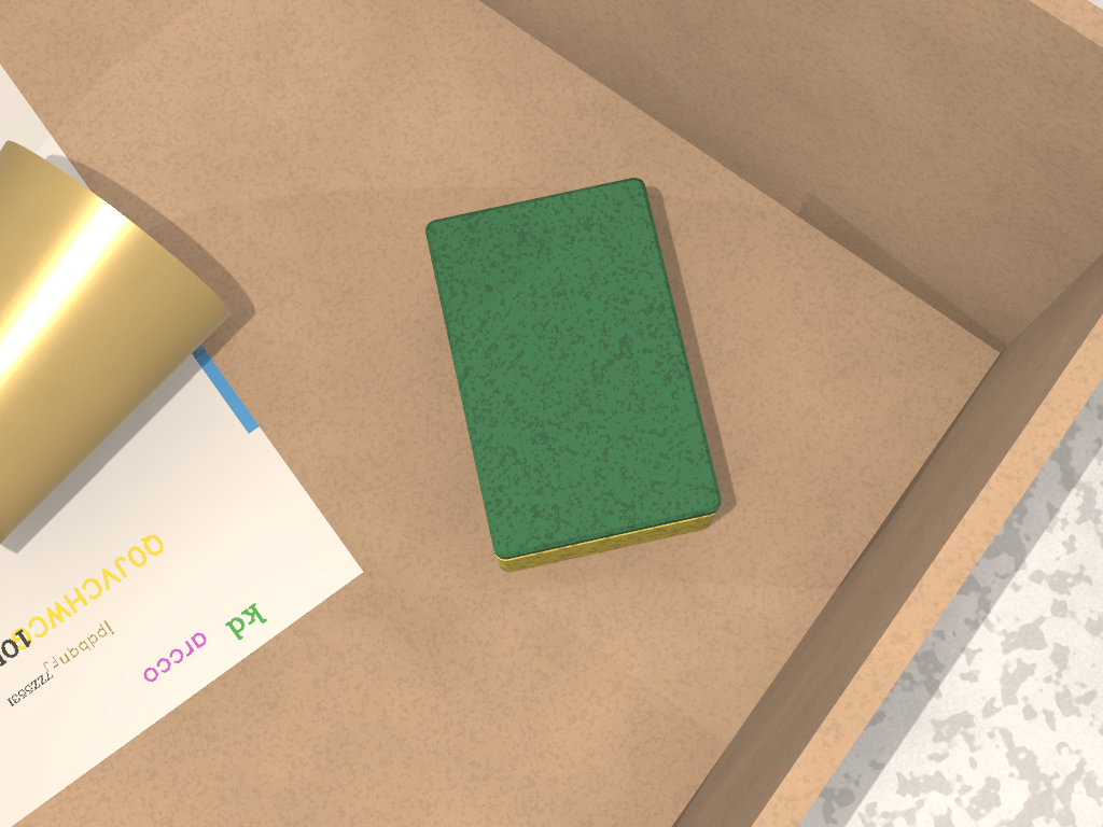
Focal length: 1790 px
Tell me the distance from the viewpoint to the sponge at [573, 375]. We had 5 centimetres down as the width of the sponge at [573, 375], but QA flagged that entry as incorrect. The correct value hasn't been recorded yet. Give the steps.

Real size ≈ 5.6 cm
Endpoints: (461, 398), (684, 349)
Size in the image = sqrt((684 - 461)^2 + (398 - 349)^2) = 228 px
Depth = focal length * real size / size in the image = 1790 * 5.6 / 228 = 44.0 cm
